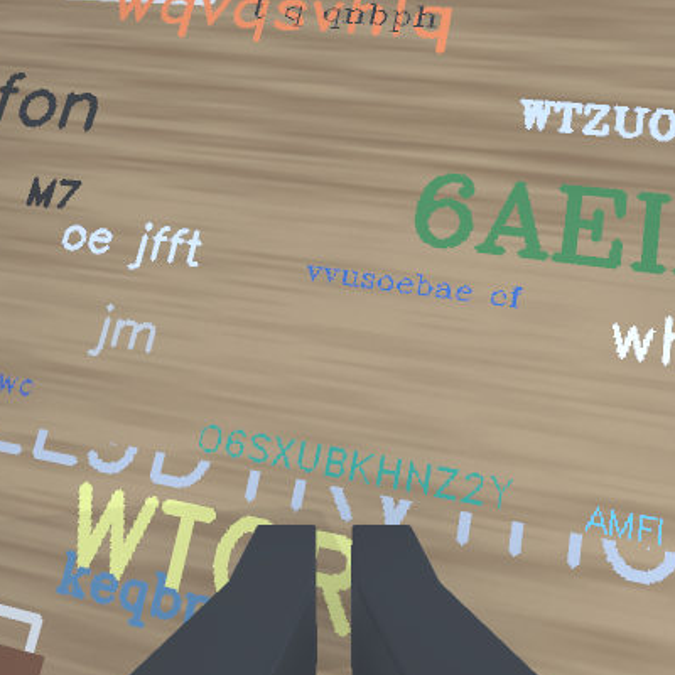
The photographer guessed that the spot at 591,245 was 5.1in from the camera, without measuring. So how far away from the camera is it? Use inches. Approx. 5.7in
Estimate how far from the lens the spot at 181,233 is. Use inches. Approx. 6.3in
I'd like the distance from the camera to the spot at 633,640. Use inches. Approx. 5in
